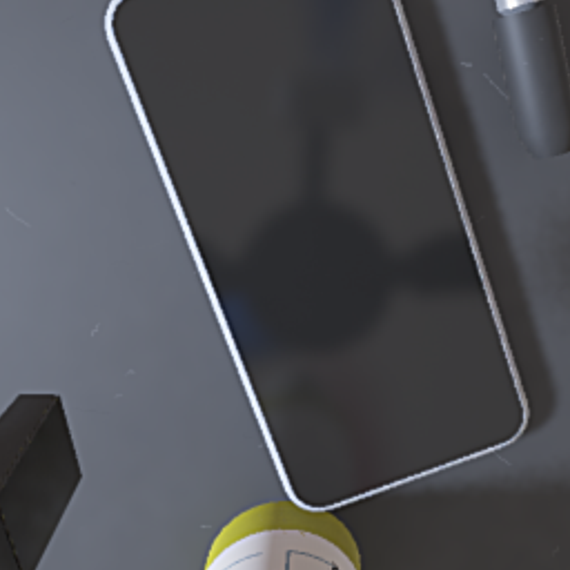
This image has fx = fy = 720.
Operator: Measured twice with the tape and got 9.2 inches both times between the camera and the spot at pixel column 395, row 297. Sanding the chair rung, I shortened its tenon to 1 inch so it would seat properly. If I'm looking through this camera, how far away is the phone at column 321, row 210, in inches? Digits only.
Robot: 9
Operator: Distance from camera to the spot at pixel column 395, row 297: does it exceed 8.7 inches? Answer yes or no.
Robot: yes
